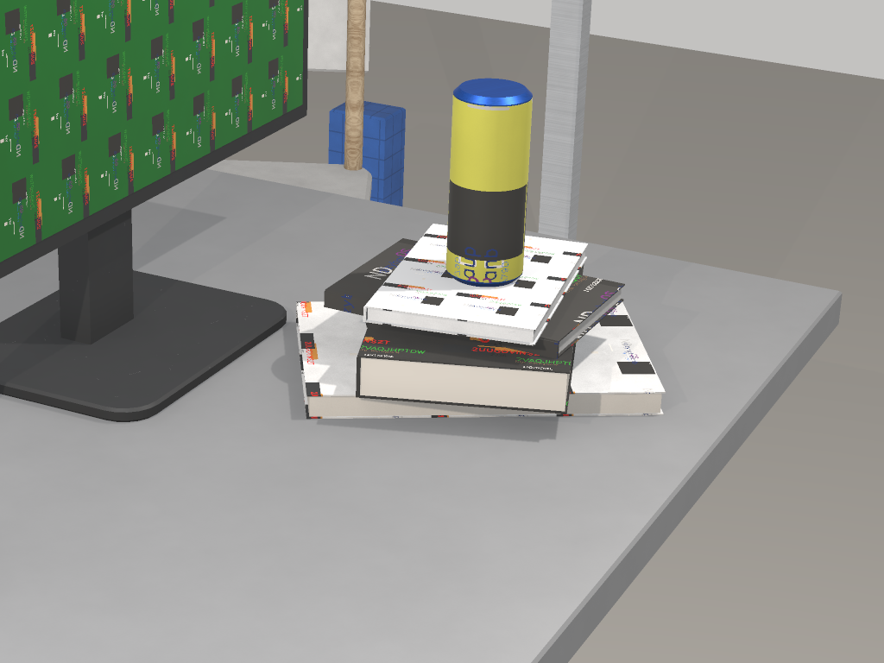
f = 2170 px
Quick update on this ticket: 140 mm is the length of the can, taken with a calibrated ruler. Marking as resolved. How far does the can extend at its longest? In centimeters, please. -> 14 cm
